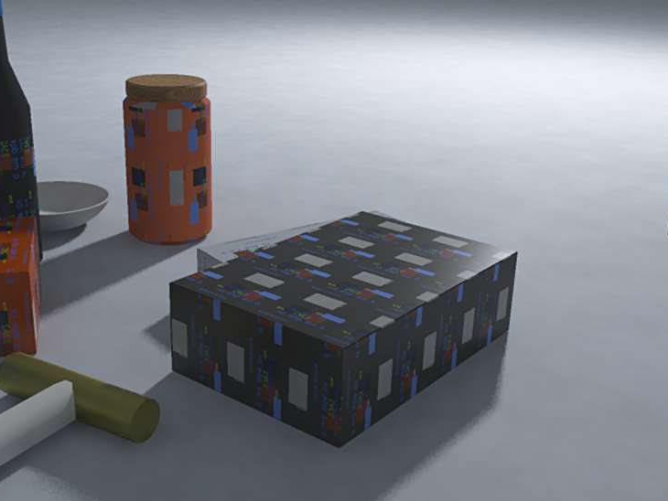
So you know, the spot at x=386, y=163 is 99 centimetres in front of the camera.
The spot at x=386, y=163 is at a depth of 99 centimetres.
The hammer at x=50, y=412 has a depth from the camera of 43 centimetres.
